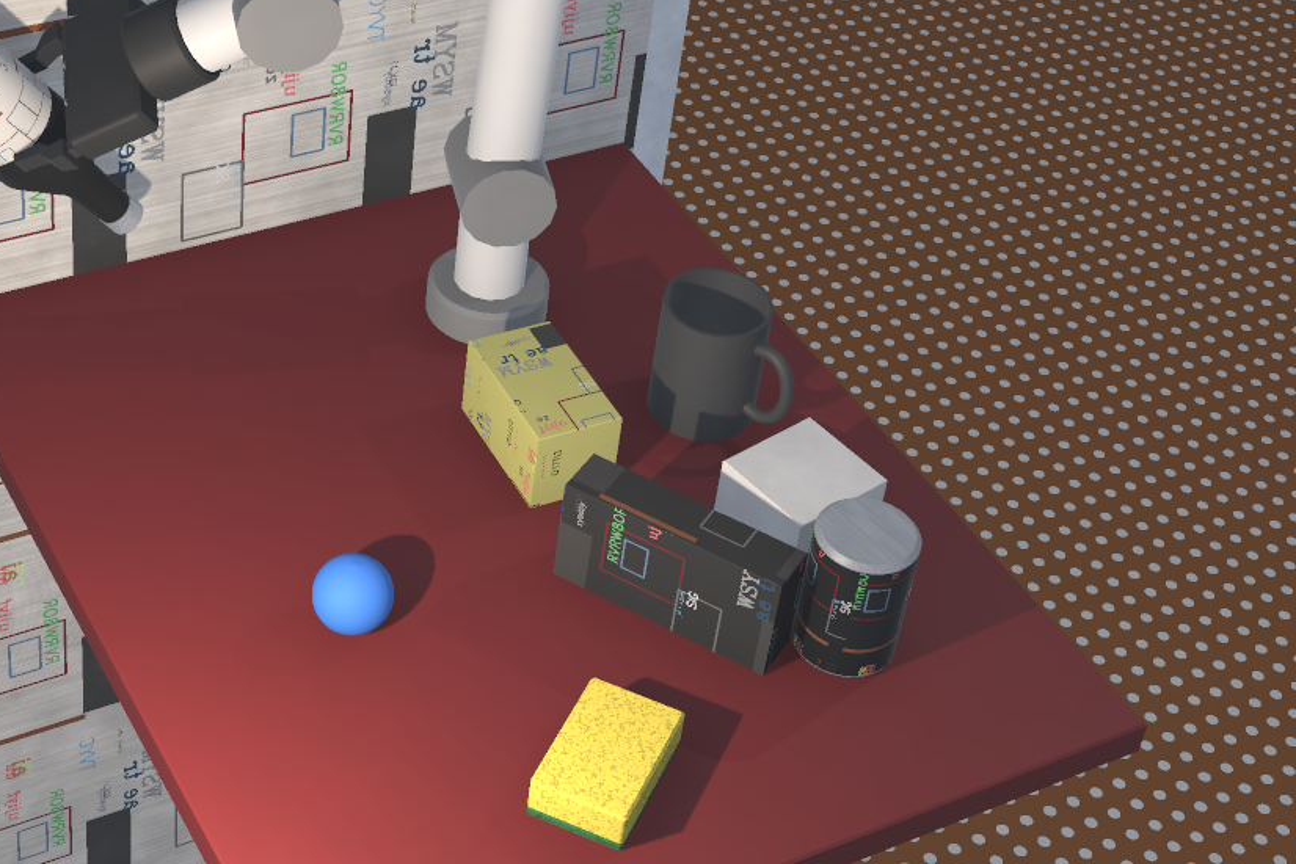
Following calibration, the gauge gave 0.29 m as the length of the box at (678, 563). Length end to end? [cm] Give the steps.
Physical size = 29.0 cm (your figure)
There's nothing to calculate: the length is 29.0 cm.
